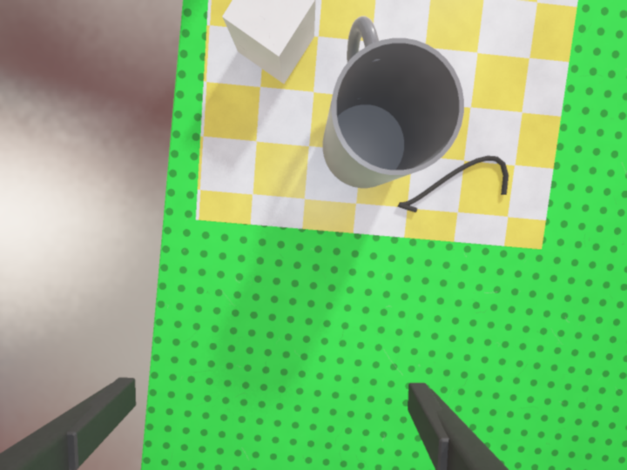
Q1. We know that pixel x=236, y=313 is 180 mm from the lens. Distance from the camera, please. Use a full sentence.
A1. Pixel x=236, y=313 has a depth from the camera of 180 mm.

